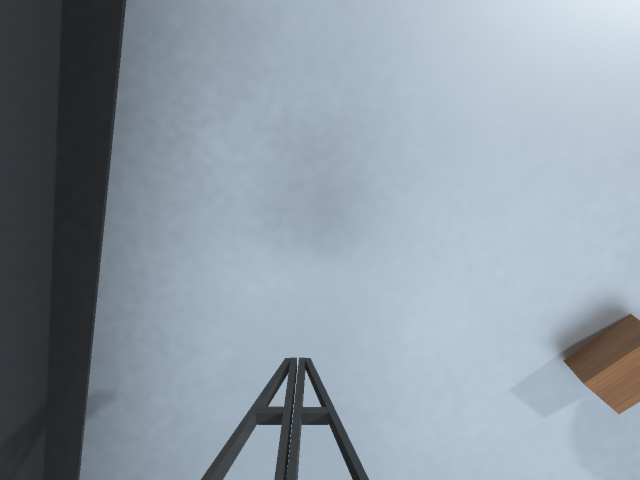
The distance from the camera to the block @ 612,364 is 16.4 centimeters.
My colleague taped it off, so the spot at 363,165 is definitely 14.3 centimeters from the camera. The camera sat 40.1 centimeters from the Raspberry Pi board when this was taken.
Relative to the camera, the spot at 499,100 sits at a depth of 13.4 centimeters.
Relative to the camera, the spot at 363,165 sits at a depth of 14.3 centimeters.
